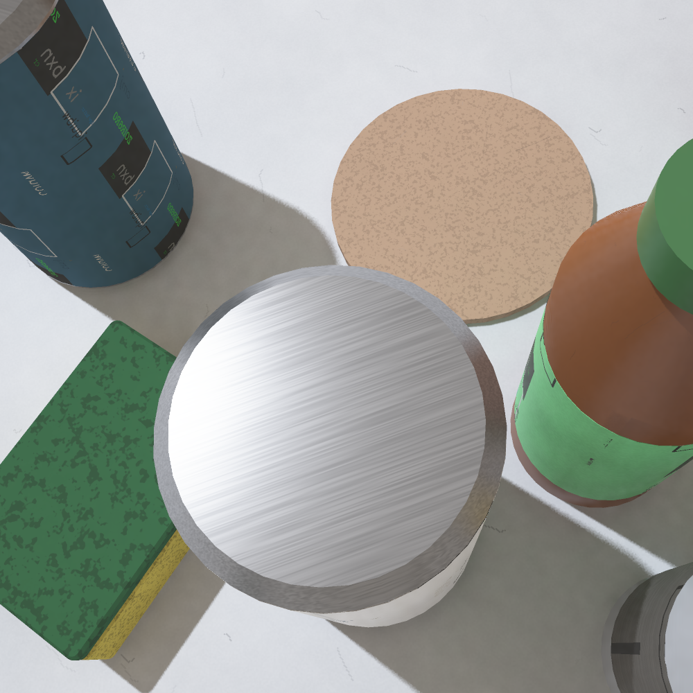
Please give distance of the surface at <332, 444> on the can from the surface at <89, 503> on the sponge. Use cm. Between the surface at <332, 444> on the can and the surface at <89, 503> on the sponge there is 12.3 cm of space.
12.3 cm
